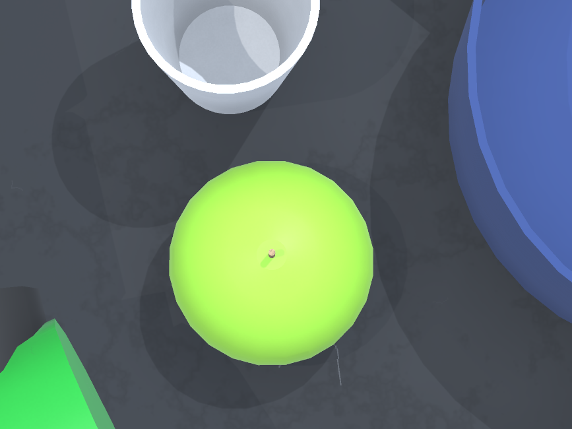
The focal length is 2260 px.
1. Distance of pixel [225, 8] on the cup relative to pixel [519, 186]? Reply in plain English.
A straight line from pixel [225, 8] on the cup to pixel [519, 186] would be 137 mm long.
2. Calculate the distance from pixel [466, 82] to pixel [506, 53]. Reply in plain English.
Going straight from pixel [466, 82] to pixel [506, 53] covers 108 mm.
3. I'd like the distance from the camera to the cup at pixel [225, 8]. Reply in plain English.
The camera depth at the cup at pixel [225, 8] is 904 mm.
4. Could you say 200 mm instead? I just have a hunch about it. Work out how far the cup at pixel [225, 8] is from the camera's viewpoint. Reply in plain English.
The distance from the camera to the cup at pixel [225, 8] is 904 mm.
